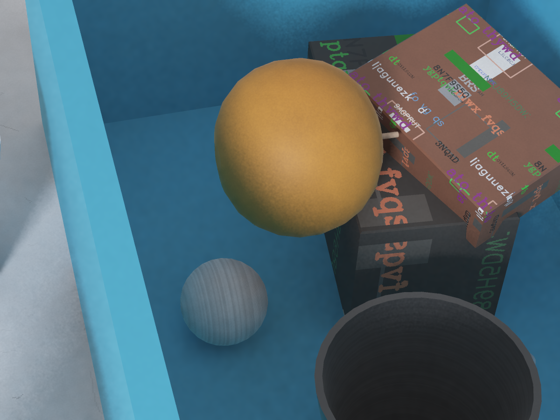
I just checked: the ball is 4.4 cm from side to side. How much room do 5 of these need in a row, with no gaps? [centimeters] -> 22 cm.
